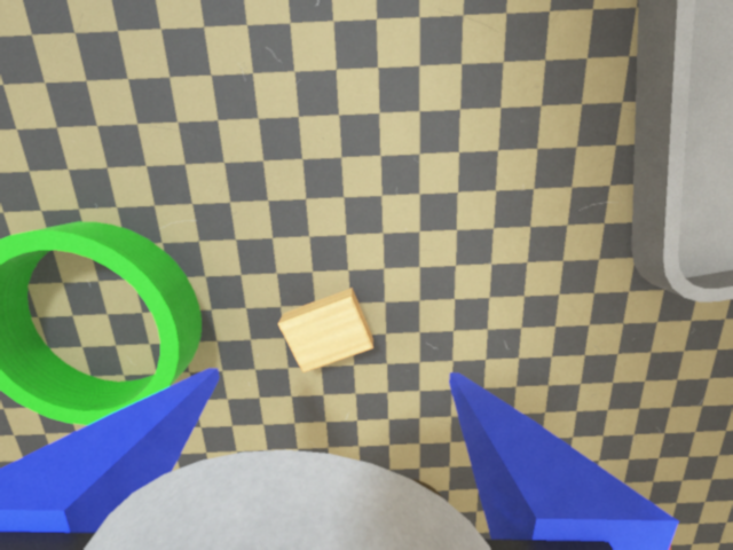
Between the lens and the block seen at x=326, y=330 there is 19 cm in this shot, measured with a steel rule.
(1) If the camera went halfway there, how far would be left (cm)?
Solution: 9.5
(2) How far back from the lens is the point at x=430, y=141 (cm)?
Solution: 17.9
